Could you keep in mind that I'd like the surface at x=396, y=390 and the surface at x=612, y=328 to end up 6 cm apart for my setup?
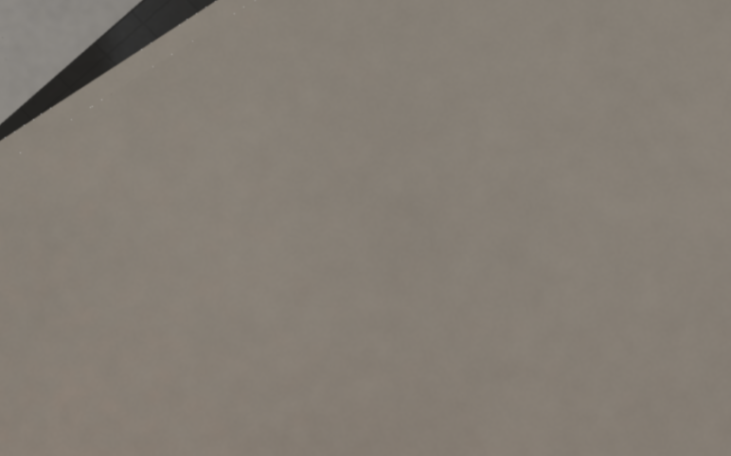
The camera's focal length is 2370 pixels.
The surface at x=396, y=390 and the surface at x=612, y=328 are 4 cm apart.
